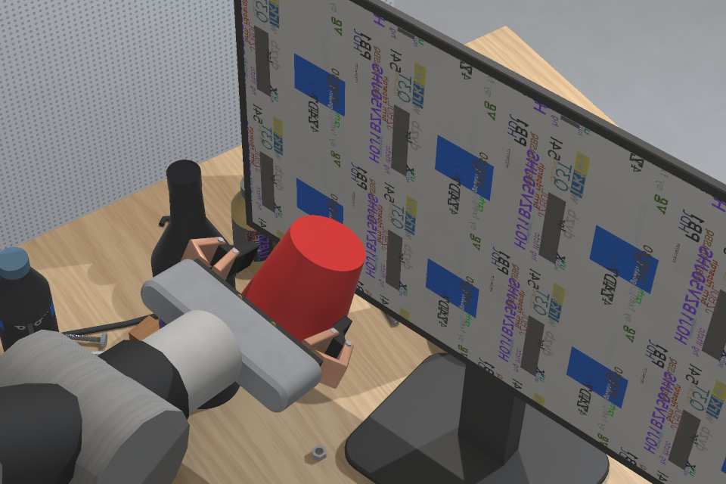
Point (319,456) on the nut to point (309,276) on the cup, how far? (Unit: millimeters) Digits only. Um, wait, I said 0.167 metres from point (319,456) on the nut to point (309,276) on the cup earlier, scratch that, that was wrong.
365
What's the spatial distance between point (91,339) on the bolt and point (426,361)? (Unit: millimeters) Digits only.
344
